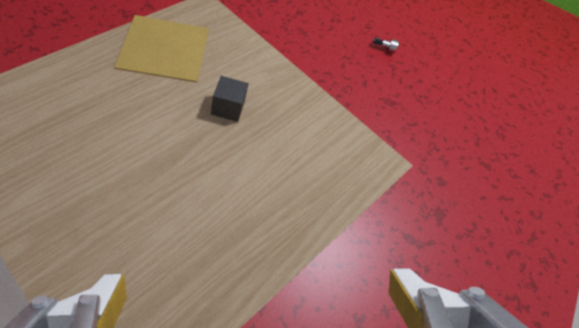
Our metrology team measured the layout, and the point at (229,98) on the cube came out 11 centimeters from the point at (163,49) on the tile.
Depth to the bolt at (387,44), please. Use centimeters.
About 49.6 centimeters
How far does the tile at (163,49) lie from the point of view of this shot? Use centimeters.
About 42.5 centimeters
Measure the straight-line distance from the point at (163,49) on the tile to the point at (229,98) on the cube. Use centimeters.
11 centimeters
